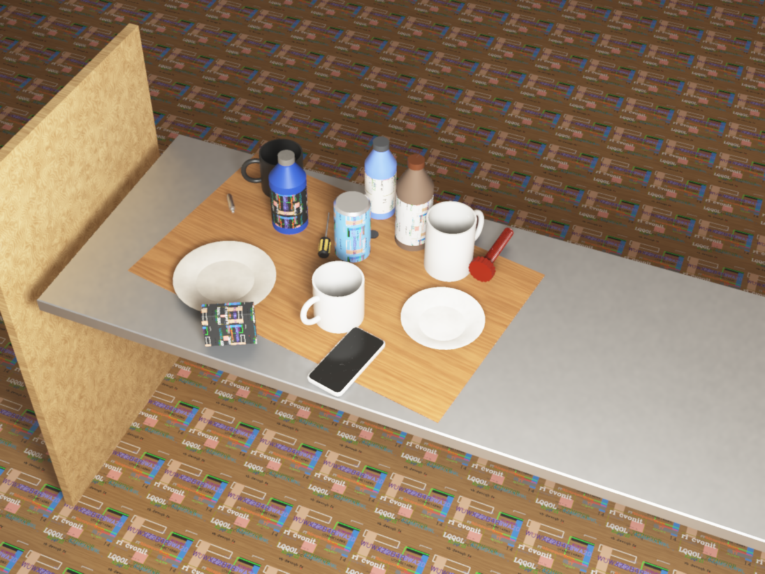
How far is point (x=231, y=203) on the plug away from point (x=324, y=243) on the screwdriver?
0.22 m.
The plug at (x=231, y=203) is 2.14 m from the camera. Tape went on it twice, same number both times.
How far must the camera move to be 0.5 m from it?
1.64 m.
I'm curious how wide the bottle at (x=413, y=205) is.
0.06 m.
